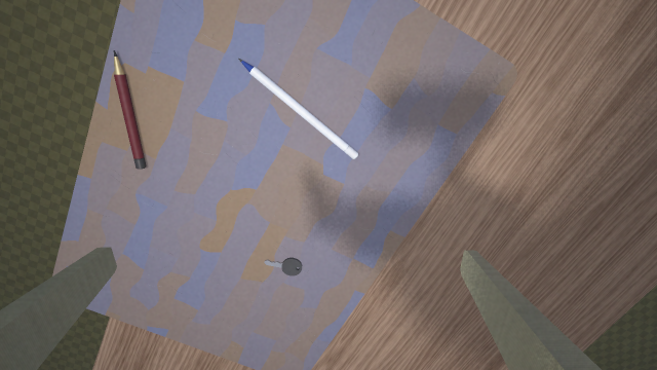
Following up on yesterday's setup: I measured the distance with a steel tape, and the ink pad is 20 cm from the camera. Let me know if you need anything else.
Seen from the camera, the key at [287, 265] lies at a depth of 37 cm.
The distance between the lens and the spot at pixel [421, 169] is 33 cm.
